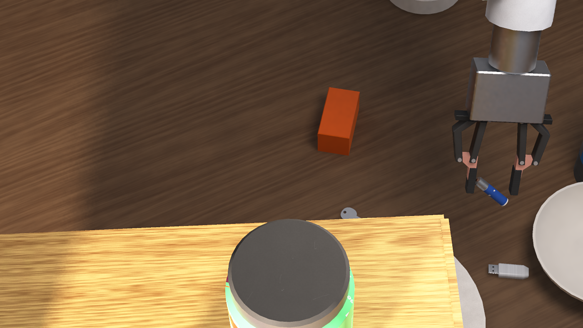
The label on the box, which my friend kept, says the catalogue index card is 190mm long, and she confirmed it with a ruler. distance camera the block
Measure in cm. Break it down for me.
Real size ≈ 8.5 cm
Edge pixels: (331, 152), (345, 89)
Size in the image = √((345 - 331)² + (152 - 89)²) = 65 px
Focal length ≈ 1060 px
Depth = focal length × real size / size in the image = 1060 × 8.5 / 65 = 138.6 cm
